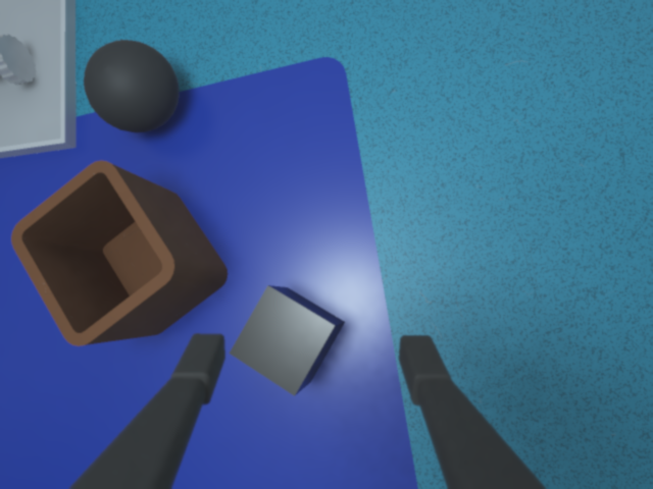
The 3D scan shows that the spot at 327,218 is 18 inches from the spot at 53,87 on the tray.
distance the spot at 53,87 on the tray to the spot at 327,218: 18 inches
